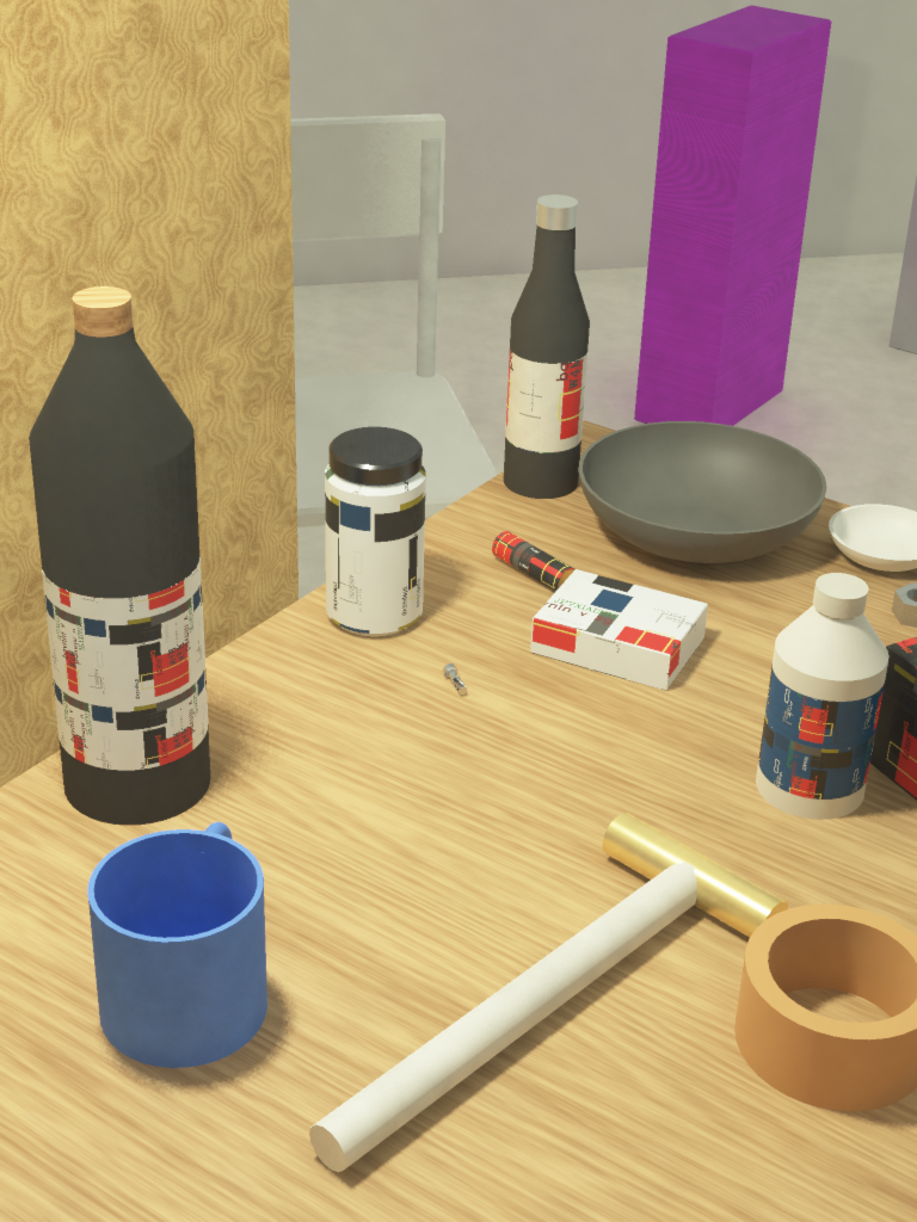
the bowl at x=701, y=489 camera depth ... 145 cm
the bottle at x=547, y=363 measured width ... 5.8 cm
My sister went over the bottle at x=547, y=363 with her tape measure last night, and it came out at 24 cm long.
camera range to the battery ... 135 cm
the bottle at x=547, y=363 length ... 24 cm
